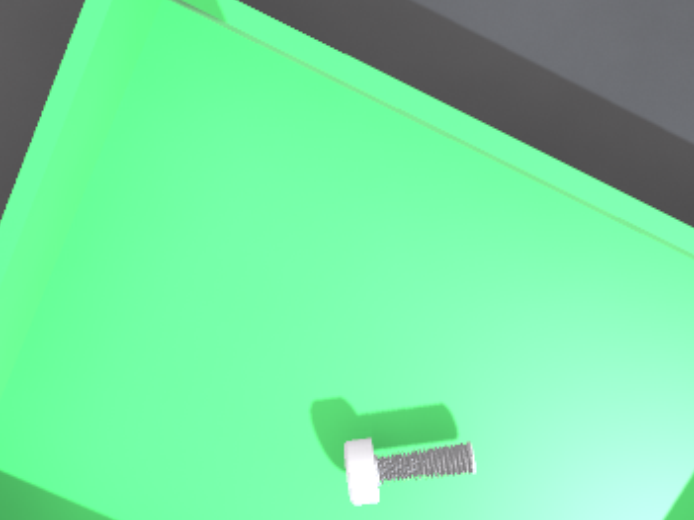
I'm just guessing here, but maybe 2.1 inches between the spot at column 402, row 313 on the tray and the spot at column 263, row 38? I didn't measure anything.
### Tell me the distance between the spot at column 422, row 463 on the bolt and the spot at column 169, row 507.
about 3.2 inches

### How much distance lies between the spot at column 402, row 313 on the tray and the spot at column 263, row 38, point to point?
about 3.7 inches

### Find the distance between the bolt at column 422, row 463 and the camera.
about 9.1 inches

